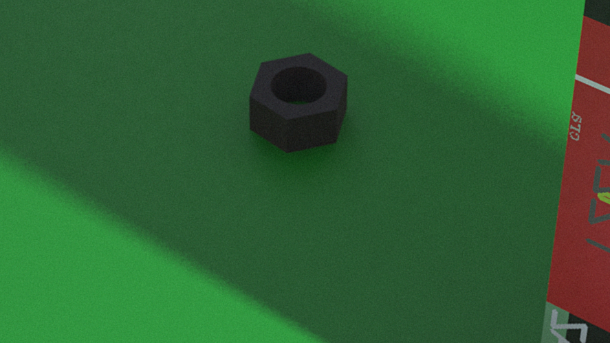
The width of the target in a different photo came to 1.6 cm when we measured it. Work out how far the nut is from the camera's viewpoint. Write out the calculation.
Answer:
Physical size ~ 2.1 cm
Edge pixels: (249, 102), (346, 102)
Size in the image = 346 - 249 = 97 px
Focal length ~ 2200 px
Depth = focal length * physical size / size in the image = 2200 * 2.1 / 97 = 47.6 cm
